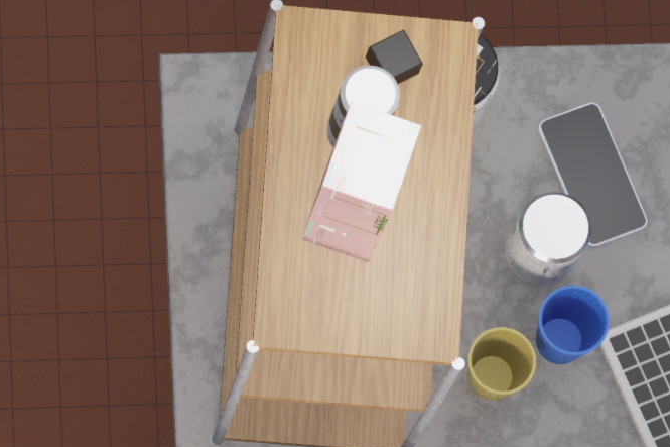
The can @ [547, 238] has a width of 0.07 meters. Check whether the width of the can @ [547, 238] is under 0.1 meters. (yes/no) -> yes
